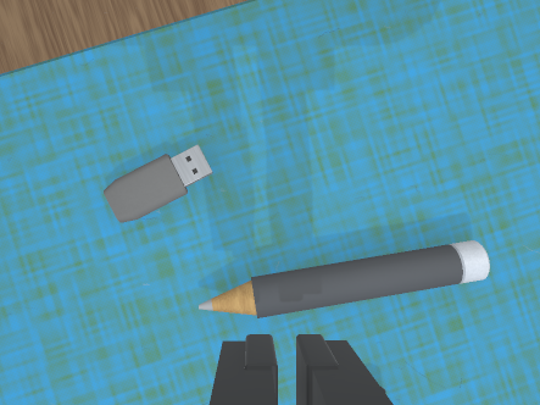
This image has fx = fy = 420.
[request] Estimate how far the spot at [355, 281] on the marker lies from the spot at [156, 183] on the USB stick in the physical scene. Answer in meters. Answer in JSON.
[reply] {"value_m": 0.08}
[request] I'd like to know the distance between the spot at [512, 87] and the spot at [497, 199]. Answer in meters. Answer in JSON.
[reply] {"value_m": 0.05}
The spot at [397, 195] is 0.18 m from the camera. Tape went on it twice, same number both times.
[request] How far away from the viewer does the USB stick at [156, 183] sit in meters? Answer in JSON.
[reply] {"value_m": 0.17}
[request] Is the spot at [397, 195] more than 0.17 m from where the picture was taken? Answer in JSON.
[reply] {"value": true}
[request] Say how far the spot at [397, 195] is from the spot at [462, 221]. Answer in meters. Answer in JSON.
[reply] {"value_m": 0.03}
